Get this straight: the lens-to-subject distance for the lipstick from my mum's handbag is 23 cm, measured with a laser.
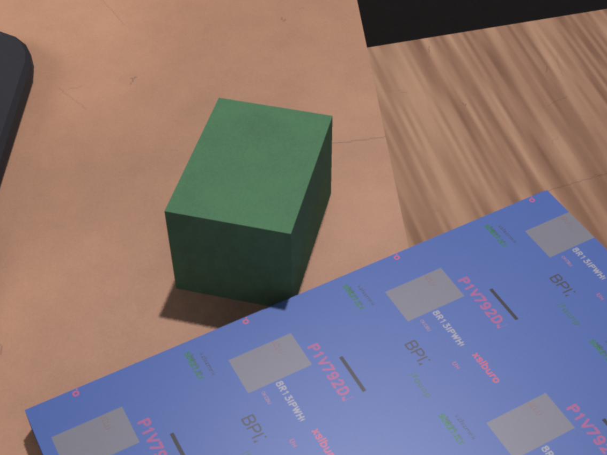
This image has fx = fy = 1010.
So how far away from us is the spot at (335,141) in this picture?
40.2 cm
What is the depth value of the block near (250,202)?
32.5 cm
